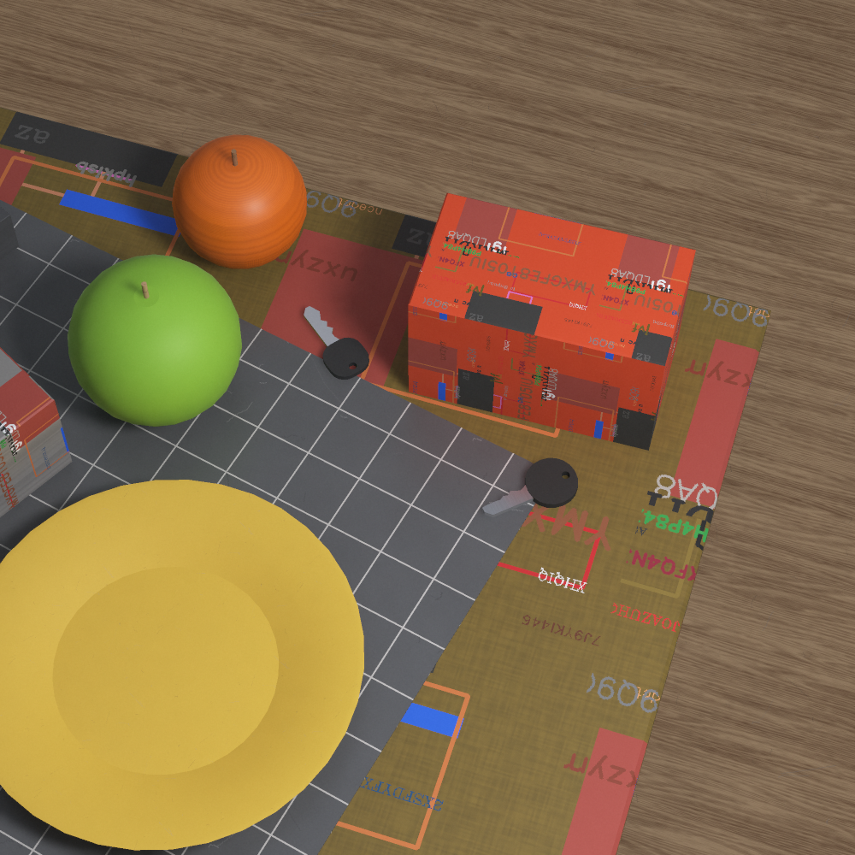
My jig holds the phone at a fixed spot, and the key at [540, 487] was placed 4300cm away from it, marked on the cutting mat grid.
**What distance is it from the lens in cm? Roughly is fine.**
About 99cm, going by the photo. Is 4300cm a typo?

